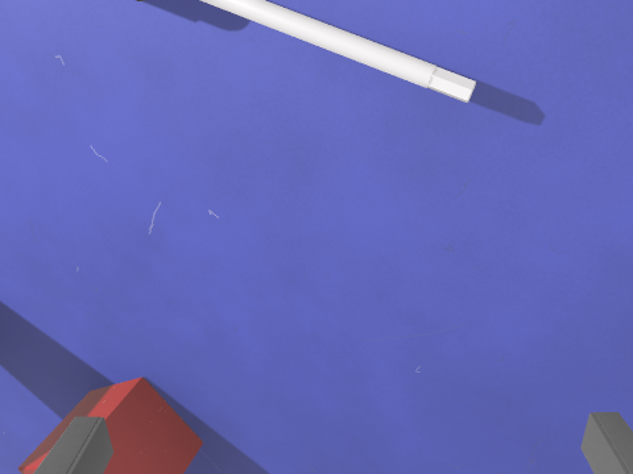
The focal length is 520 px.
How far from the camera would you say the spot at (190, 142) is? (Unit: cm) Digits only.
16.9
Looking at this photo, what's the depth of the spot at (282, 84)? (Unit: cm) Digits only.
14.5
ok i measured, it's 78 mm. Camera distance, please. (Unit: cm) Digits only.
7.8
